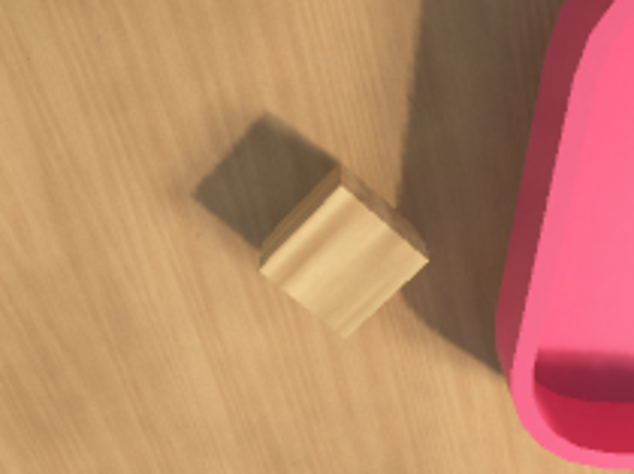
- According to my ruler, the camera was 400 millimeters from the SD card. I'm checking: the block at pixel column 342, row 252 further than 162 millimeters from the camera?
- Yes
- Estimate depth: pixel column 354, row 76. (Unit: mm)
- ~229 millimeters
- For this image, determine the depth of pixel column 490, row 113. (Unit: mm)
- ~233 millimeters
